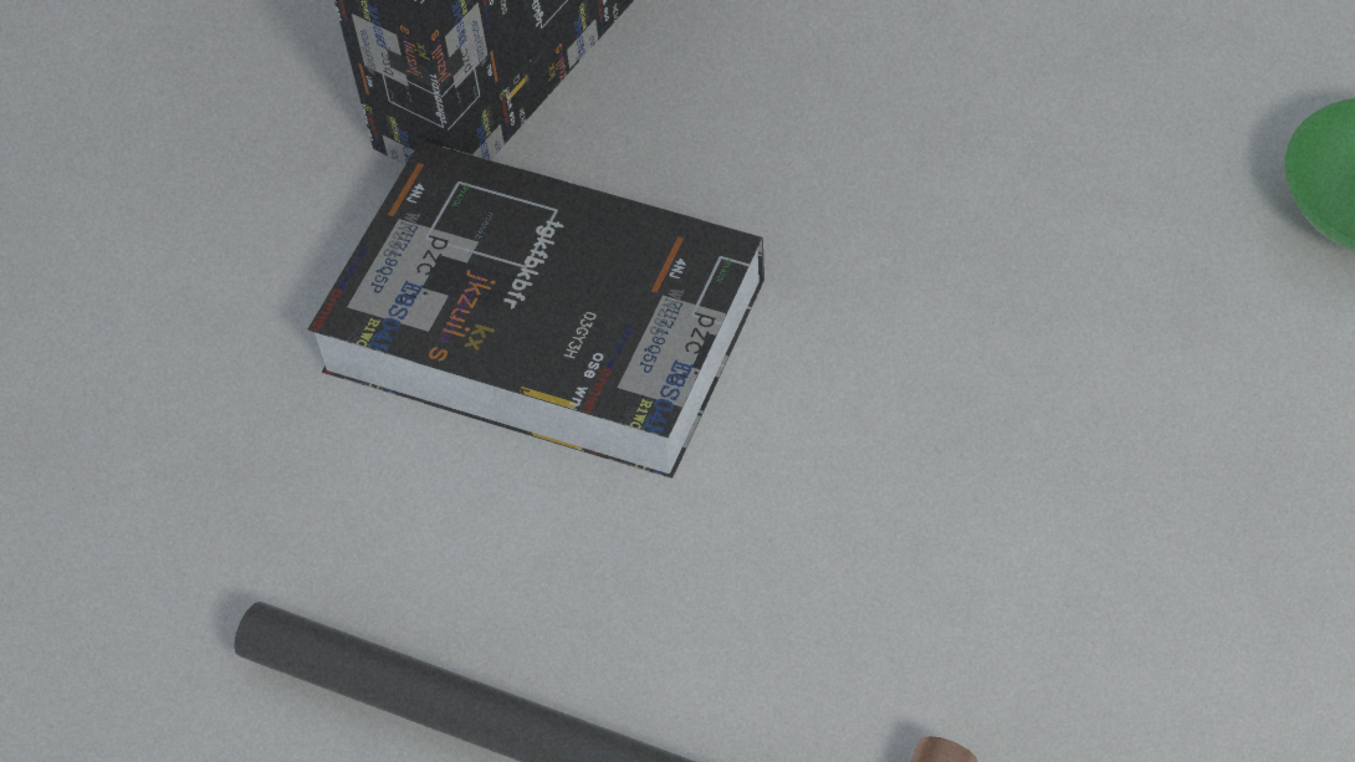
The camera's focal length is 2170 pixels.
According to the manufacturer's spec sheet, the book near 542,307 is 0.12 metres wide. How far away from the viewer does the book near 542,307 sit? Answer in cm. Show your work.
Physical size = 12.0 cm, as given
Edge pixels: (499, 425), (572, 183)
Size in the image = sqrt((572 - 499)^2 + (425 - 183)^2) = 253 px
Distance = focal length * physical size / size in the image = 2170 * 12.0 / 253 = 102.9 cm
